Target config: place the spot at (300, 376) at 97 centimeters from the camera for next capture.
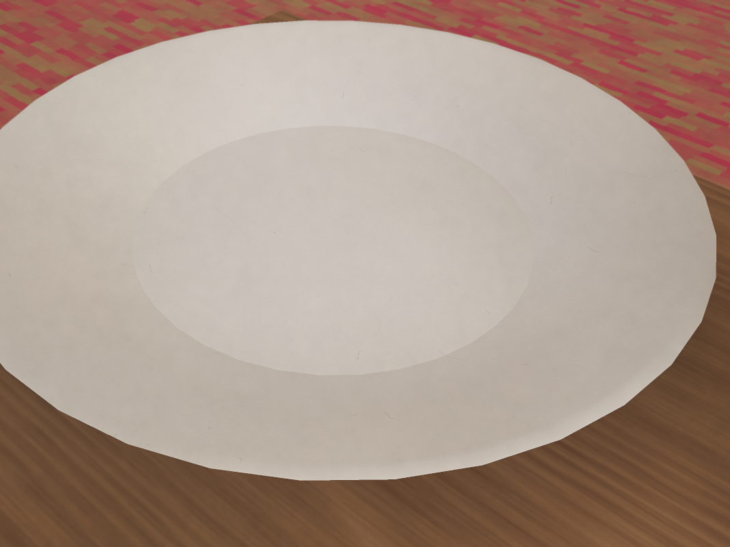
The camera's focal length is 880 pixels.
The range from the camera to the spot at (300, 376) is 19 centimeters.
